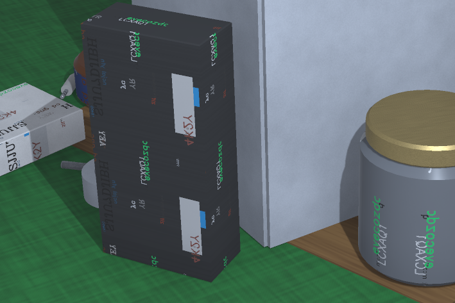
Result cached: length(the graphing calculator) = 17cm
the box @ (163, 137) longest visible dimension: 17.1cm
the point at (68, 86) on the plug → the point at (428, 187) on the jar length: 40.5cm
